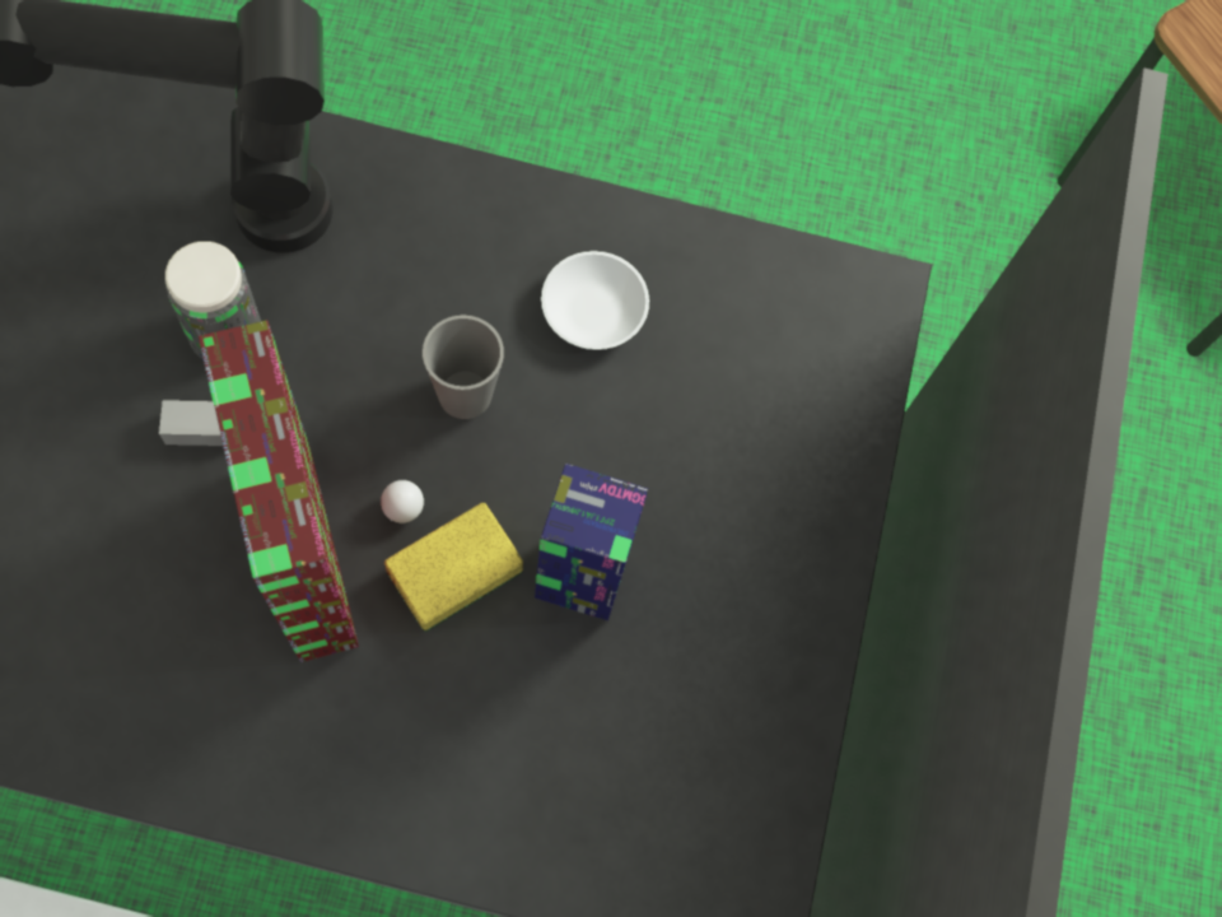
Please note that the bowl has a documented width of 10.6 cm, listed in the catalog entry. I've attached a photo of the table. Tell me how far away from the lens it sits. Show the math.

Actual size ≈ 10.6 cm (as stated)
Opposite edges: (542, 300), (648, 300)
Size in the image = 648 - 542 = 106 px
Focal length ≈ 1520 px
Distance from the camera = focal length · actual size / size in the image = 1520 · 10.6 / 106 = 152.0 cm
